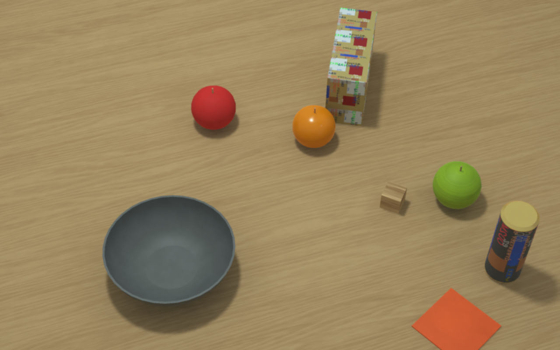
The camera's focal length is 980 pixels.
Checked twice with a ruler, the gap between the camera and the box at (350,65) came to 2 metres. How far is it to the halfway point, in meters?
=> 1 m
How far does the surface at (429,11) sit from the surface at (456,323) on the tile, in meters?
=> ~0.85 m
